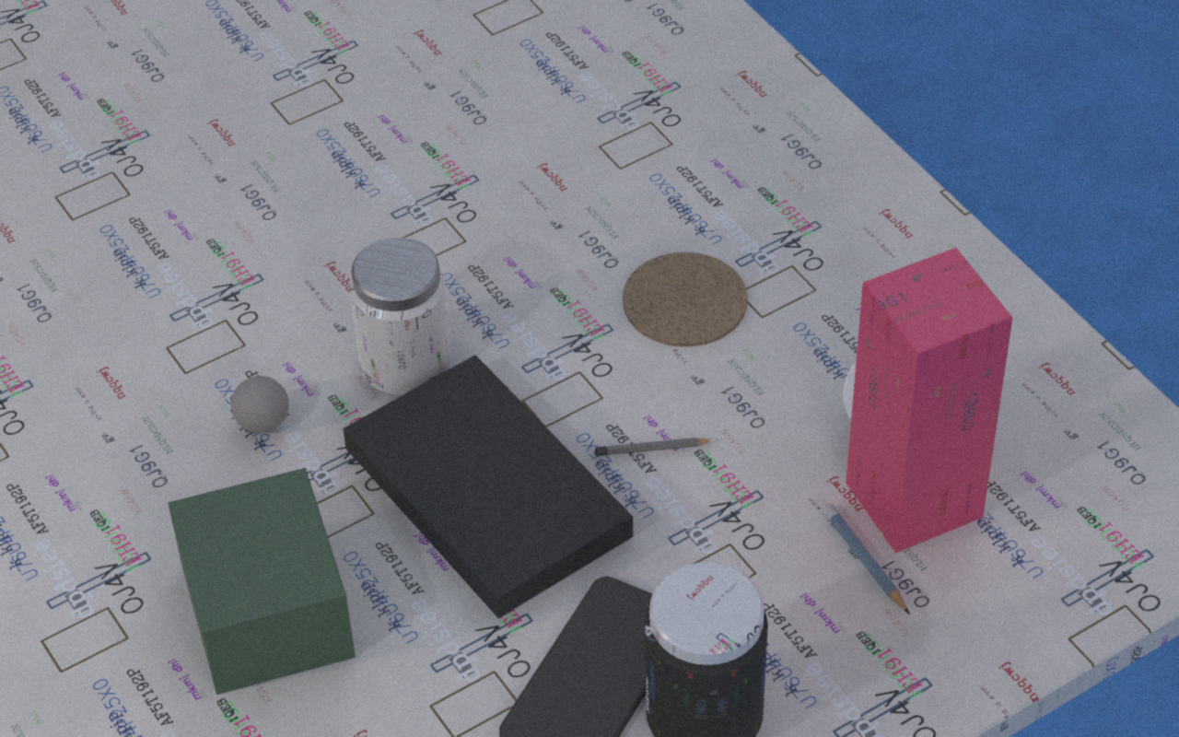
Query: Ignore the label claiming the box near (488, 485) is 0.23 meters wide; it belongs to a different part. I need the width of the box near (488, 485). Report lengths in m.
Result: 0.12
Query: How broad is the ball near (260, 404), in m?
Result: 0.04
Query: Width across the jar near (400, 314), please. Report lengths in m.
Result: 0.07
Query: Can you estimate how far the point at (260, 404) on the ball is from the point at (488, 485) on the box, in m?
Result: 0.18
